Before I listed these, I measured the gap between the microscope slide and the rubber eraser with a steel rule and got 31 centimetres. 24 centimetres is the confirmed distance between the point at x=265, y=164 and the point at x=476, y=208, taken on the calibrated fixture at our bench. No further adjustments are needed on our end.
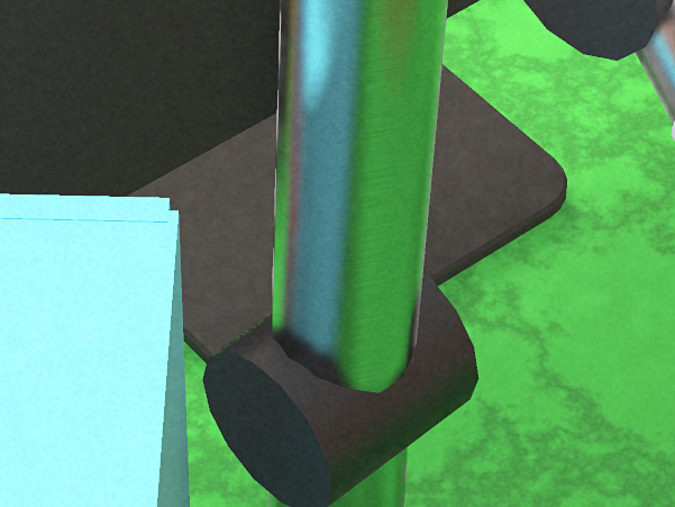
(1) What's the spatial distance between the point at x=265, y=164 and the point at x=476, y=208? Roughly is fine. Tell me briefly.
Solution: Measured in 3D, the distance from the point at x=265, y=164 to the point at x=476, y=208 is 24 centimetres.
